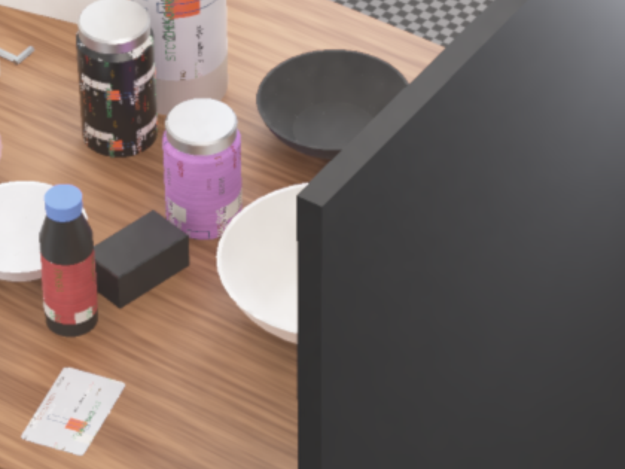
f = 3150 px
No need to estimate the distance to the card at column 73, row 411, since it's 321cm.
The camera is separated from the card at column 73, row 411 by 321cm.
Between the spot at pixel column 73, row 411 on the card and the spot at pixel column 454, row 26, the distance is 213cm.
